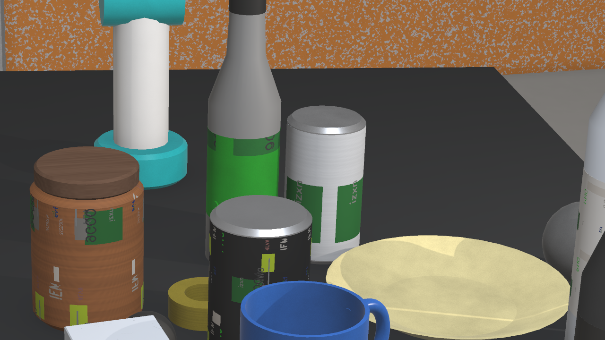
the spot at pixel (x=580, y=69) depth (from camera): 417.5cm
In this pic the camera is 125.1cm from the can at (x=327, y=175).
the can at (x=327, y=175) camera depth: 125.1cm
